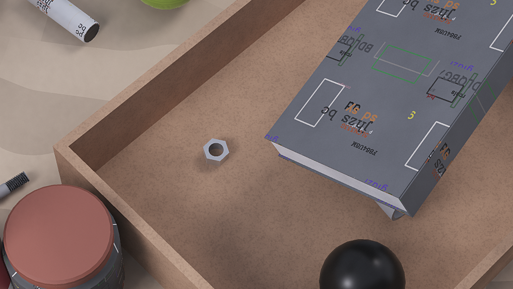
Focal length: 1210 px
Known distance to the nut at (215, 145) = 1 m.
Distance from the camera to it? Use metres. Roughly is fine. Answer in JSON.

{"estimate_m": 1}

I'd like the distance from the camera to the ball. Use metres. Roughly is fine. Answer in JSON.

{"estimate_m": 0.89}

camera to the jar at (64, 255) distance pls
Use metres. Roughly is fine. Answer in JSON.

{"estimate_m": 0.86}

